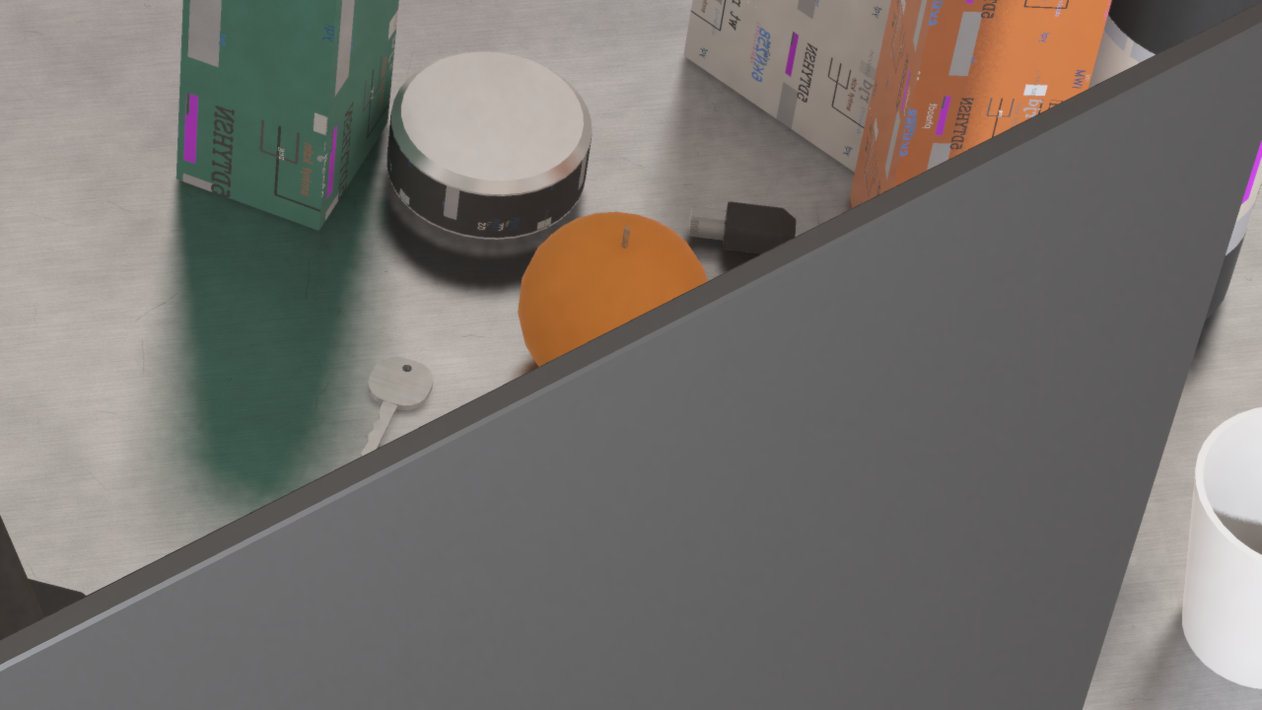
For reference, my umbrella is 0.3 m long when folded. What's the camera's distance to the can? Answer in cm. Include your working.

True size ≈ 8.4 cm
Edge pixels: (390, 131), (588, 159)
Size in pixels = √((588 − 390)² + (159 − 131)²) = 200 px
Focal length ≈ 4090 px
Distance = focal length × true size ÷ size in pixels = 4090 × 8.4 ÷ 200 = 171.8 cm
